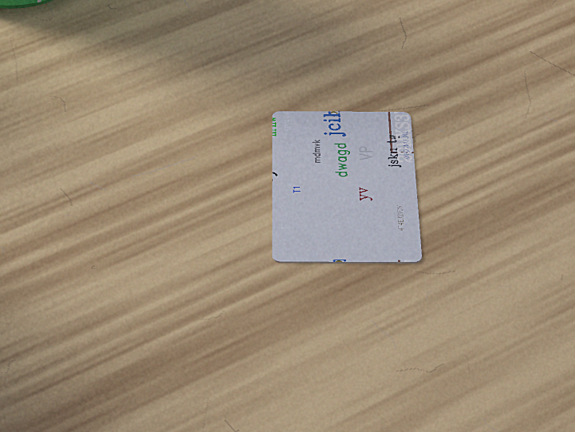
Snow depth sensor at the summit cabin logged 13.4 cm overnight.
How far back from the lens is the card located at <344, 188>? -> 78.7 cm
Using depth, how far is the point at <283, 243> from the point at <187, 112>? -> 8.5 cm
